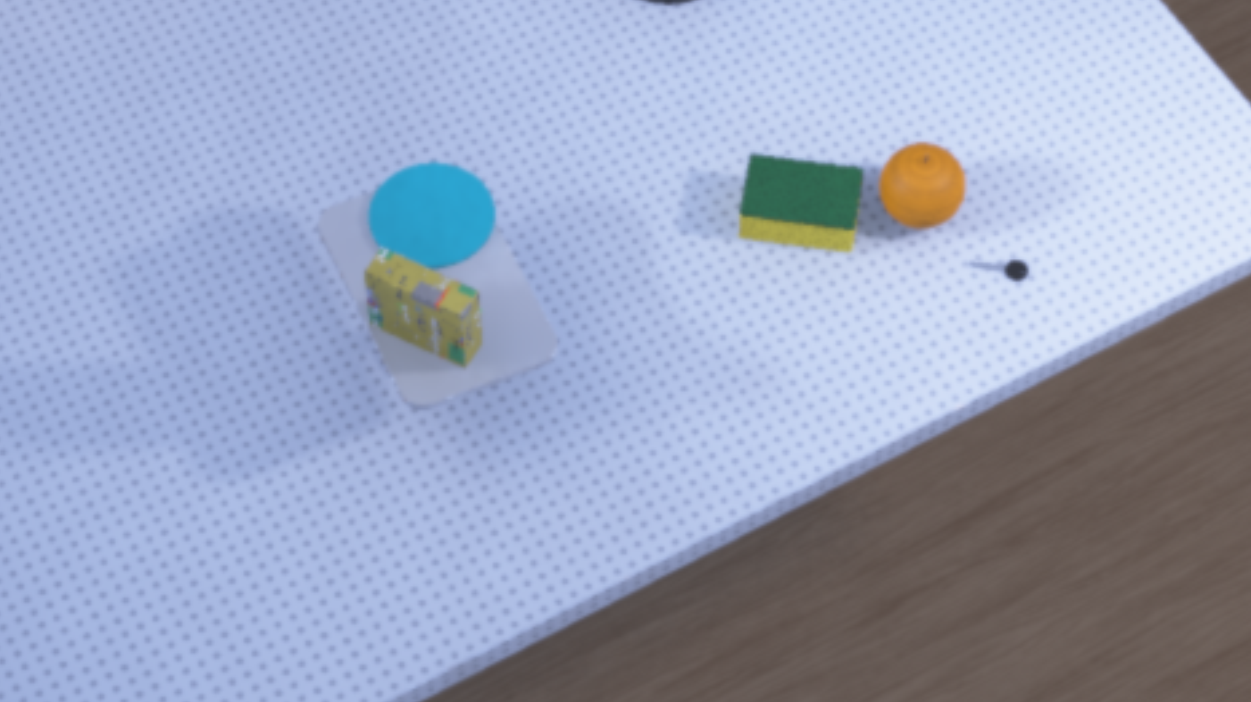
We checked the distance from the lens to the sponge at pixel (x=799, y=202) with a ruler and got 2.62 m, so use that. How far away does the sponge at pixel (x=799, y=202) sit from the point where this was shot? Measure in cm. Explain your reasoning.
Depth ≈ 262.0 cm (from the question)
There's nothing to calculate: the depth is 262.0 cm.
